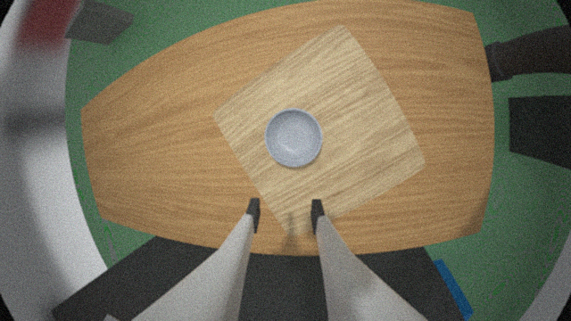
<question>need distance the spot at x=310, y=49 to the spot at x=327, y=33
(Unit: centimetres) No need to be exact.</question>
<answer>About 5 cm</answer>
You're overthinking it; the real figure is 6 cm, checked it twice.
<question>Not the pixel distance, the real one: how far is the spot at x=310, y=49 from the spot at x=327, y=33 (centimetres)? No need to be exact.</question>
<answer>6 cm</answer>
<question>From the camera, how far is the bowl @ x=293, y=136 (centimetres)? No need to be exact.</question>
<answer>About 45 cm</answer>
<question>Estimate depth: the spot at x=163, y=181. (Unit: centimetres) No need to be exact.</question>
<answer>About 58 cm</answer>
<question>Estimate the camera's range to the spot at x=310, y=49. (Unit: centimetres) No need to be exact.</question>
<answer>About 41 cm</answer>
